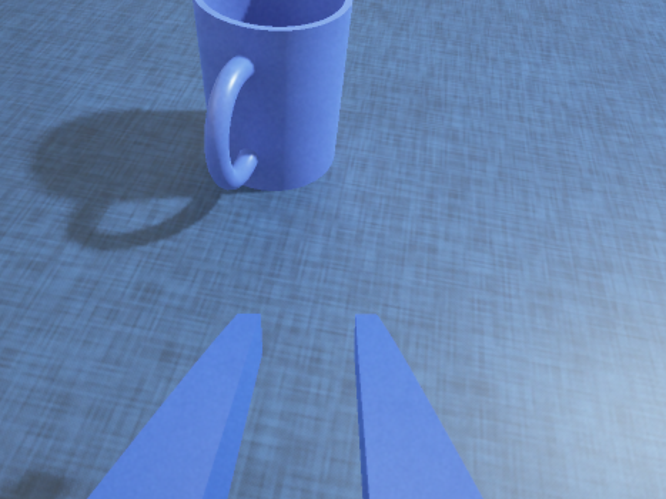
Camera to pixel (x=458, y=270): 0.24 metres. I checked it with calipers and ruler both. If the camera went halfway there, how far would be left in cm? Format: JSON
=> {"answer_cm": 12}
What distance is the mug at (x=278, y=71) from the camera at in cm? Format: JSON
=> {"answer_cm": 20.7}
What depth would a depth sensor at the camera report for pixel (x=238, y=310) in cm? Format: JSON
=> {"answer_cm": 21.6}
